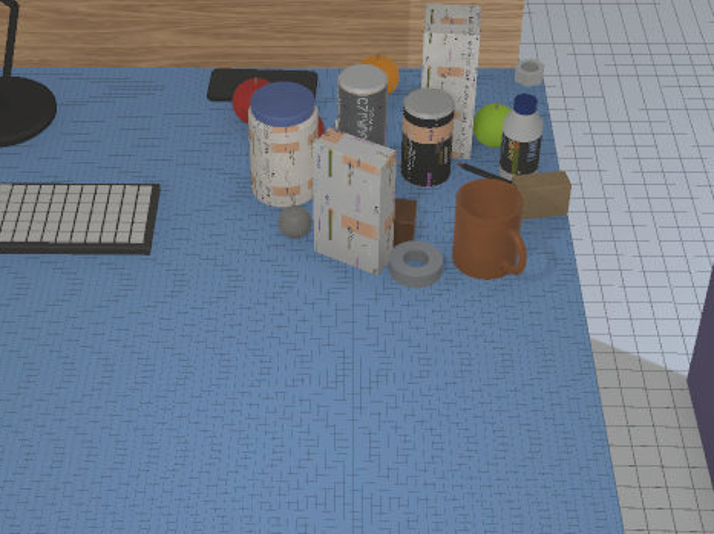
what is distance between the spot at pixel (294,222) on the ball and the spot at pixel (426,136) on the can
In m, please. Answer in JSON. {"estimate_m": 0.21}
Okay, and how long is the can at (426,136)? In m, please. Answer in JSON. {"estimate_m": 0.13}
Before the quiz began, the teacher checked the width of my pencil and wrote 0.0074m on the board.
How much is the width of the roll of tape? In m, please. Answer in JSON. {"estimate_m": 0.06}
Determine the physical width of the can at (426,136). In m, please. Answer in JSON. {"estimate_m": 0.06}
